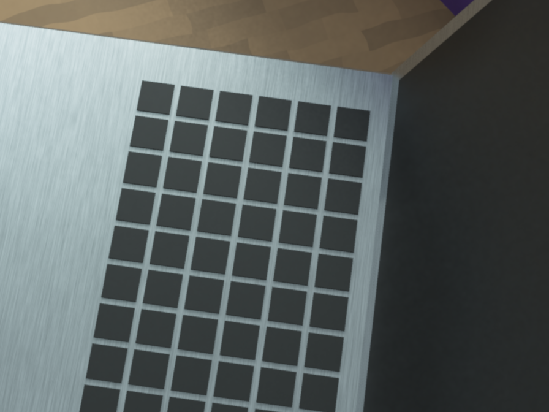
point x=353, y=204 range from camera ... 0.633 metres
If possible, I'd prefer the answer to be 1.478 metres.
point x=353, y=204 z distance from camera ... 0.633 metres
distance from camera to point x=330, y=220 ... 0.63 metres
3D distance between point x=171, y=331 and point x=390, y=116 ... 0.148 metres
